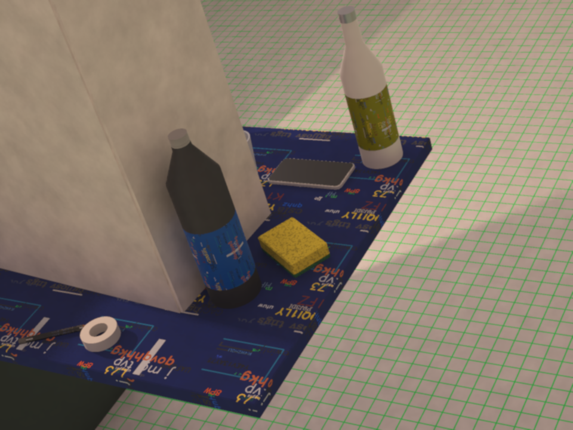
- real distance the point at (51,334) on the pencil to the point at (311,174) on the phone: 0.55 metres
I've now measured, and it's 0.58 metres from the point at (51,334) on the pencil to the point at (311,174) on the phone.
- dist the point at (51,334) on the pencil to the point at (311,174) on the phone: 0.58 metres
